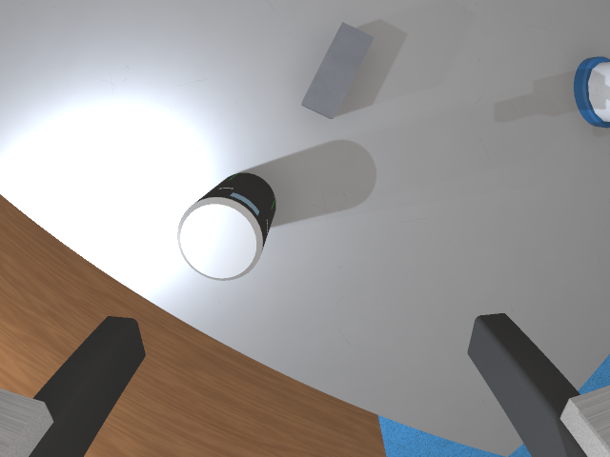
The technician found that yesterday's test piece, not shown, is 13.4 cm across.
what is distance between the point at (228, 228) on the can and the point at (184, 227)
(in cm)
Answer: 3.3 cm
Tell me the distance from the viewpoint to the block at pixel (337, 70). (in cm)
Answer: 28.3 cm
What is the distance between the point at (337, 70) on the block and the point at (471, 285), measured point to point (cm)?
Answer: 29.3 cm
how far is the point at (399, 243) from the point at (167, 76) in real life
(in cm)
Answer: 30.8 cm
